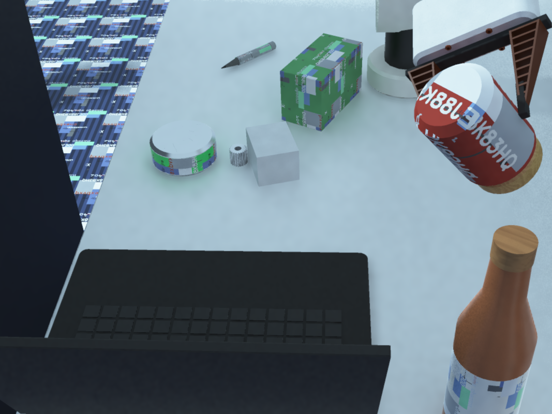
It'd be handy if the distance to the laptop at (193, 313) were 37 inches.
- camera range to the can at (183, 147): 38.5 inches.
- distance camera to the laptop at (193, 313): 31.1 inches.
